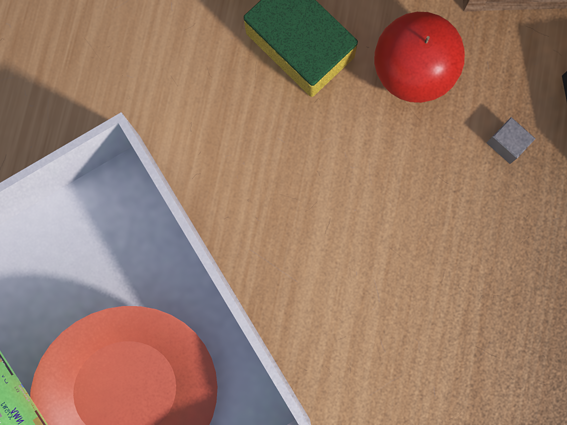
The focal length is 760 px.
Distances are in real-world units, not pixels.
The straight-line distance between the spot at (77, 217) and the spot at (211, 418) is 217 mm.
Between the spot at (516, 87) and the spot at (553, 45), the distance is 55 mm.
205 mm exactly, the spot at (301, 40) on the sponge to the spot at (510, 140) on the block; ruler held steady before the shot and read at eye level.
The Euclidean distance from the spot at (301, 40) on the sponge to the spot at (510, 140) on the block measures 205 mm.
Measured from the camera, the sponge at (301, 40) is 672 mm away.
